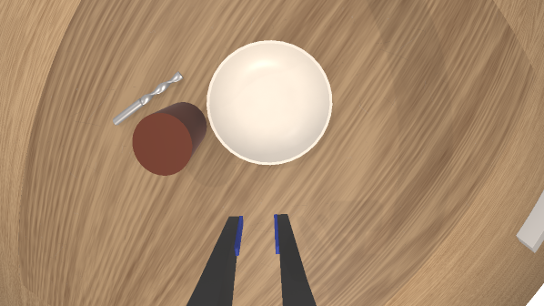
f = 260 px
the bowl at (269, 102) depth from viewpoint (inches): 11
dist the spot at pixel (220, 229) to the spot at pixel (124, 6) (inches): 12
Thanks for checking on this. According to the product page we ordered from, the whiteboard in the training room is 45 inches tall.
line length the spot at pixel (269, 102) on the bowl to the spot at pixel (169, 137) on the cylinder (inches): 5
